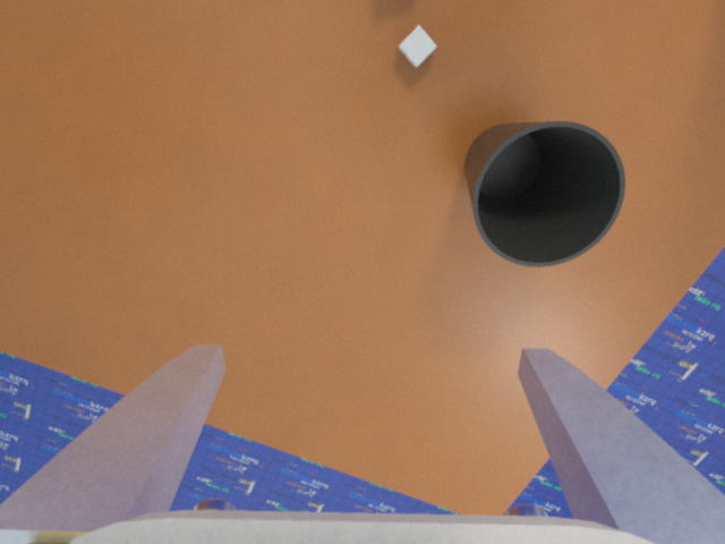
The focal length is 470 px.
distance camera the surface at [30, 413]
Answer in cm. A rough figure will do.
approx. 150 cm

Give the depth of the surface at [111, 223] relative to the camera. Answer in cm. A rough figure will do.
approx. 42 cm

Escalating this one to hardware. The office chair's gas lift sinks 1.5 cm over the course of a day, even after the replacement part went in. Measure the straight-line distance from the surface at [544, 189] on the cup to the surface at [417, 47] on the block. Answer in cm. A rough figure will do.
approx. 15 cm

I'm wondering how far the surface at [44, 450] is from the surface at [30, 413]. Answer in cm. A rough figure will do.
approx. 16 cm

